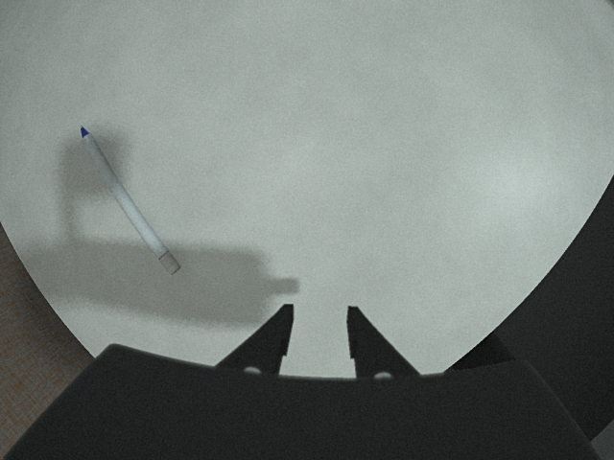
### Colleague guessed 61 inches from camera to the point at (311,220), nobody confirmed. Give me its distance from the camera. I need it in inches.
6.1

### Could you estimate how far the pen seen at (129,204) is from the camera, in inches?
6

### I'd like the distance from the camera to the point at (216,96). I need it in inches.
5.6

